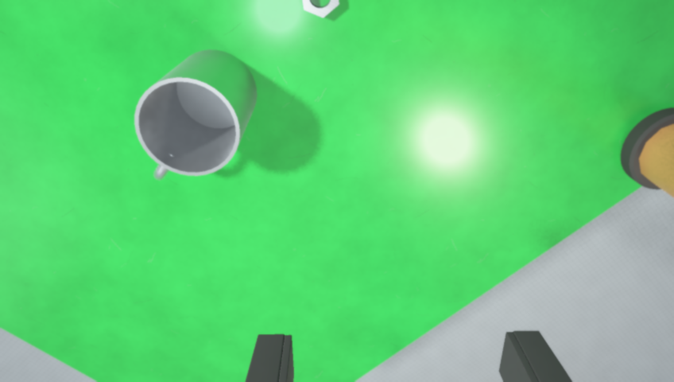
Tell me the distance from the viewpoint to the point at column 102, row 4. It's roughly 427 mm from the lens.
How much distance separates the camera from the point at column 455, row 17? Around 441 mm.
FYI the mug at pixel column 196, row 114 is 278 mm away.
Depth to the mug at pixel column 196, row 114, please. The answer is 278 mm.
